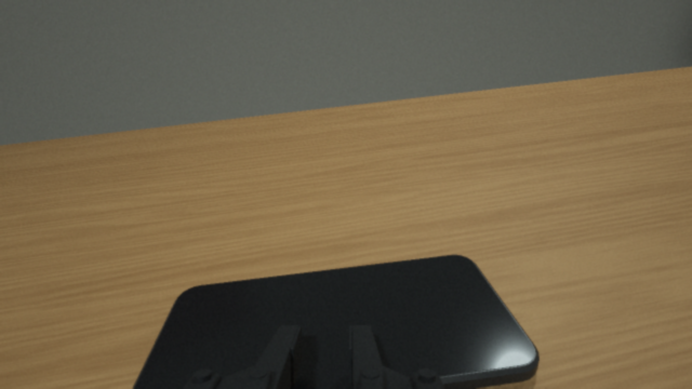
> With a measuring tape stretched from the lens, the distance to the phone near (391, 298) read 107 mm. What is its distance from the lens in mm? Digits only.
107
